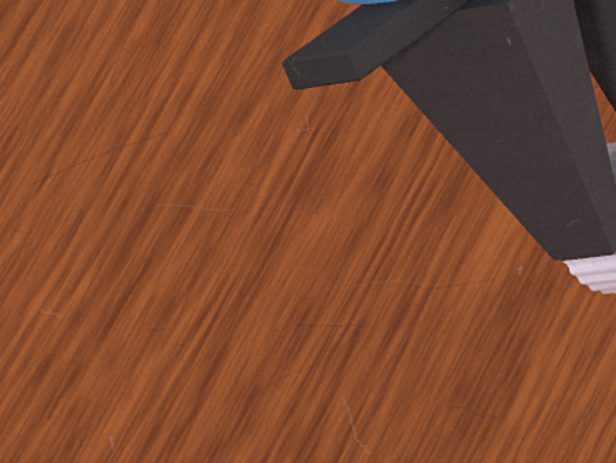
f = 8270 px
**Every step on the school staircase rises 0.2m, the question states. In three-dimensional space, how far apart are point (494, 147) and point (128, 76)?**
The distance is about 1.31m.

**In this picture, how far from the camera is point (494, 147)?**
The camera is 1.49m from point (494, 147).

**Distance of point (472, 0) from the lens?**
Roughly 1.48m.

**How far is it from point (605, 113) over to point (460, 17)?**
They're about 1.31m apart.

